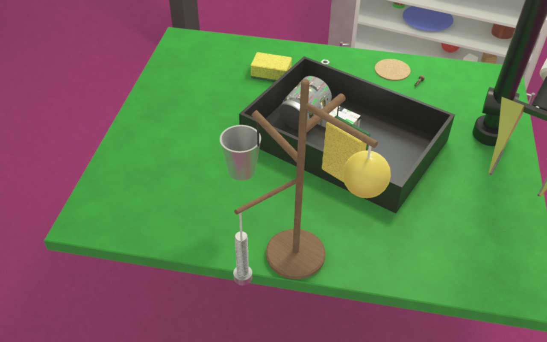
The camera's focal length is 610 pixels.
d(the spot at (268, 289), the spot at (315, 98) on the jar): 32 inches.
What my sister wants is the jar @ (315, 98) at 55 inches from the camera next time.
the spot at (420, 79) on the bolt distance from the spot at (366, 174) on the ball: 29 inches.
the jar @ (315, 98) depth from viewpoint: 52 inches.
